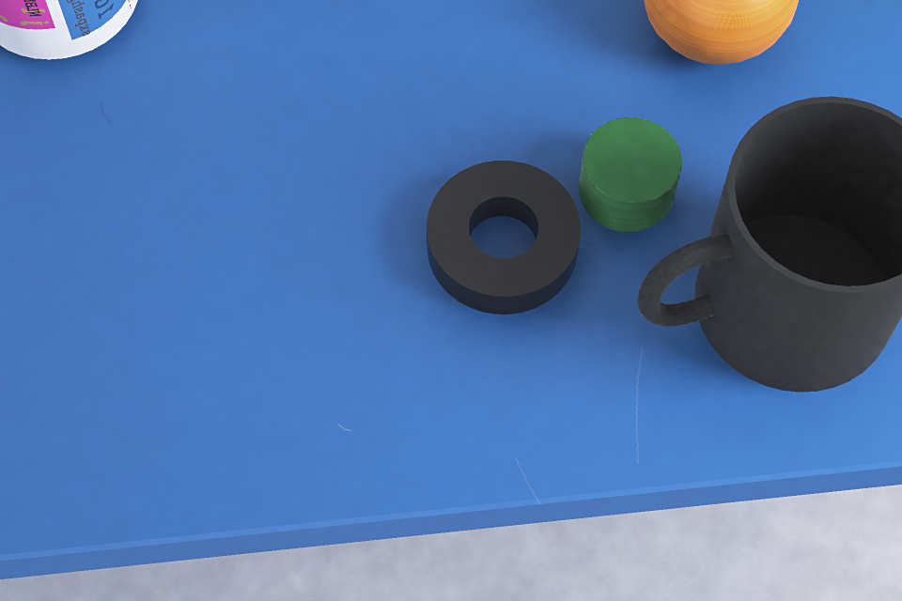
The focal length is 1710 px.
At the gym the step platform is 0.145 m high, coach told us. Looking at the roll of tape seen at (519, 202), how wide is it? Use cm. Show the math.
Depth ≈ 78.1 cm
Endpoints: (427, 237), (579, 237)
Size in the image = 579 - 427 = 152 px
Real size = depth · size in the image / focal length = 78.1 · 152 / 1710 = 6.9 cm
